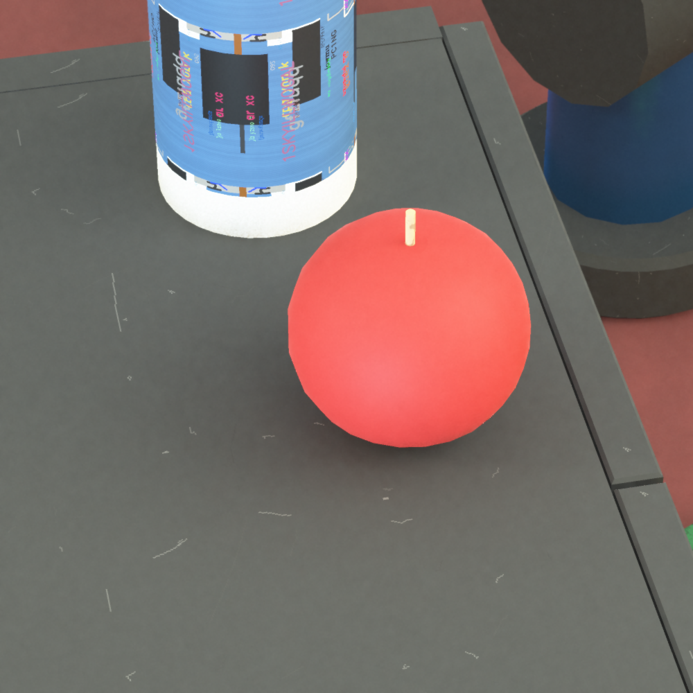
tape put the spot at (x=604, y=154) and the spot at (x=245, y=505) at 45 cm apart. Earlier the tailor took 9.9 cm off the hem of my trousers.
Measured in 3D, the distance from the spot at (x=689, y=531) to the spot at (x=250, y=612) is 37.6 cm.
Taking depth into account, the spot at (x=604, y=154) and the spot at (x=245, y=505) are 45 cm apart.
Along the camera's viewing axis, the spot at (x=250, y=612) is 60.7 cm out.
